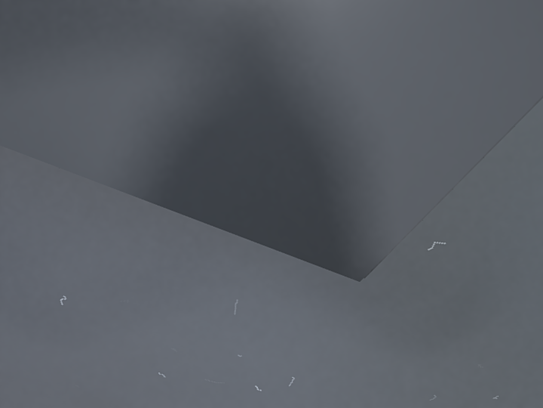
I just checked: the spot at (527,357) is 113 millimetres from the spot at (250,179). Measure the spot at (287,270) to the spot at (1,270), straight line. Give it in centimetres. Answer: 6.8
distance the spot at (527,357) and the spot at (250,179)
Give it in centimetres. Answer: 11.3
